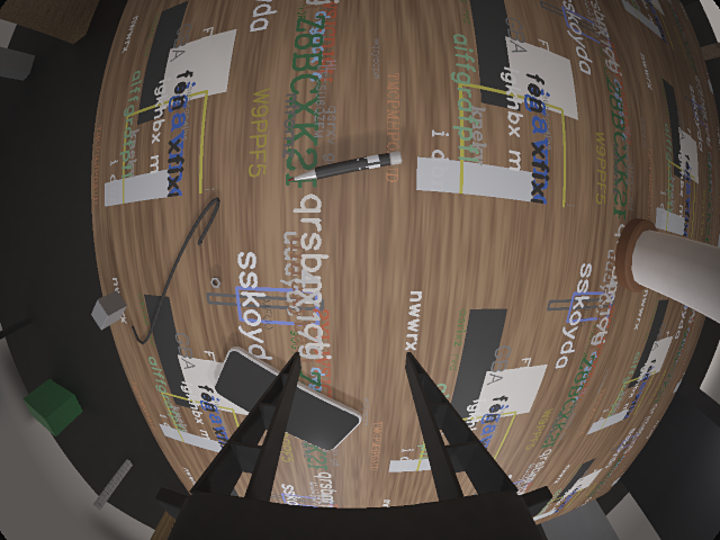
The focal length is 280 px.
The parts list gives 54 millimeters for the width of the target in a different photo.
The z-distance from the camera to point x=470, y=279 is 235 millimeters.
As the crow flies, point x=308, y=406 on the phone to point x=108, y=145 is 379 millimeters.
